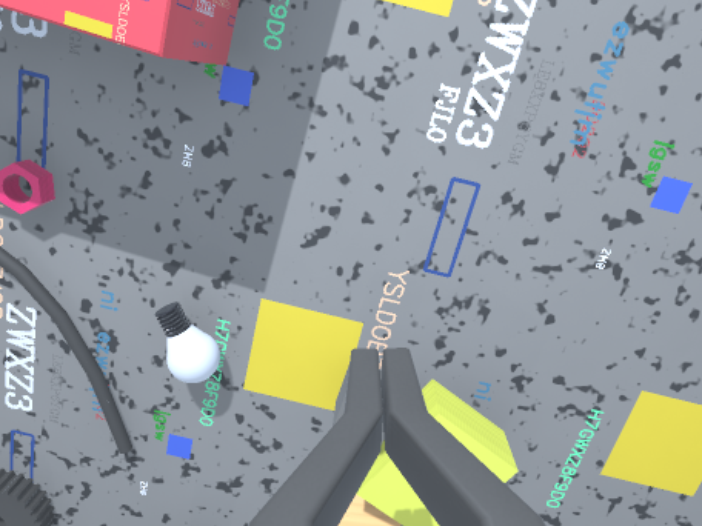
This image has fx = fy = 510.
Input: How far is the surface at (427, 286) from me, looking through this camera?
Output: 22.8 cm.
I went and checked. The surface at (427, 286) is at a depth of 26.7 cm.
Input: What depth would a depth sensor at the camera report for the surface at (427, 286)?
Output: 26.7 cm.
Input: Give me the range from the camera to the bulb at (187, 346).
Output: 26.1 cm.
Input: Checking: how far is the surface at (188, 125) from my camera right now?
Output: 24.5 cm.
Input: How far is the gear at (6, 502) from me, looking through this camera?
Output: 31.3 cm.
